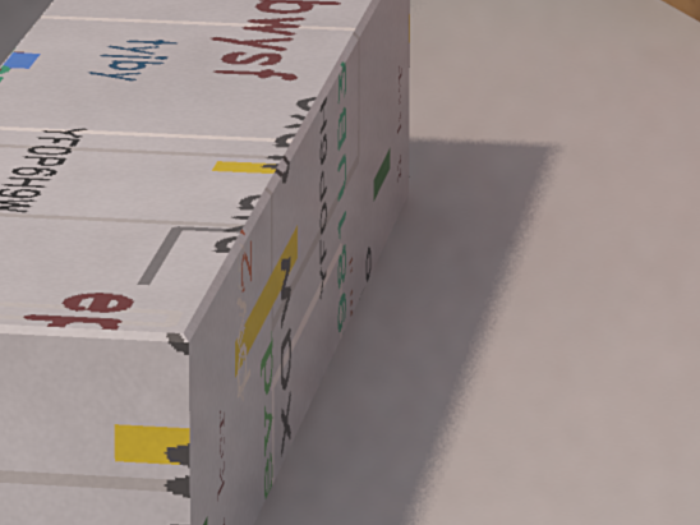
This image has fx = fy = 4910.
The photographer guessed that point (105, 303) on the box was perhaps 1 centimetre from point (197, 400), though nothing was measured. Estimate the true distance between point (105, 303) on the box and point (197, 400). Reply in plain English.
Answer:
My estimate is 1.6 centimetres.
